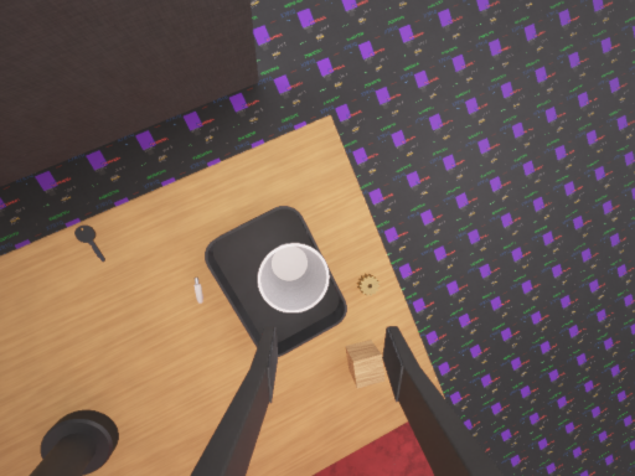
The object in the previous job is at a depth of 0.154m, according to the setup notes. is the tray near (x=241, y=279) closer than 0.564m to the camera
yes
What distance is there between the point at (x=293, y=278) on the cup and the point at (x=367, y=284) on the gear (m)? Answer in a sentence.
The direct distance between the point at (x=293, y=278) on the cup and the point at (x=367, y=284) on the gear works out to 0.116m.
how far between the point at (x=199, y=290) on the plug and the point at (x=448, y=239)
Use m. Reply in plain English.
Straight-line distance, the point at (x=199, y=290) on the plug to the point at (x=448, y=239): 1.088m.
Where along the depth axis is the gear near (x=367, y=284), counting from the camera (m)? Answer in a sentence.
The distance from the camera to the gear near (x=367, y=284) is 0.427m.
